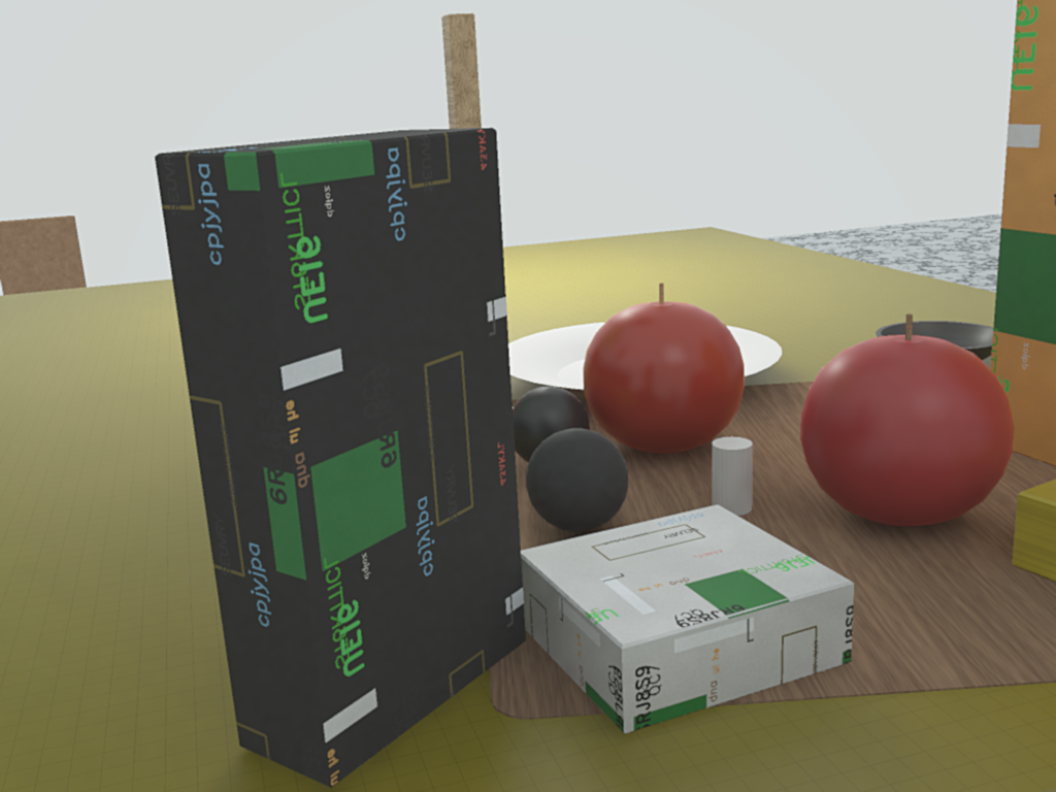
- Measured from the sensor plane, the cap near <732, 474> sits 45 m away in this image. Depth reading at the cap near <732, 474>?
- About 45.1 centimetres, going by the photo. Is 45 m a typo?
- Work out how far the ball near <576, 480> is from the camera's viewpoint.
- 42.5 centimetres
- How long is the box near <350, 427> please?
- 16.9 centimetres
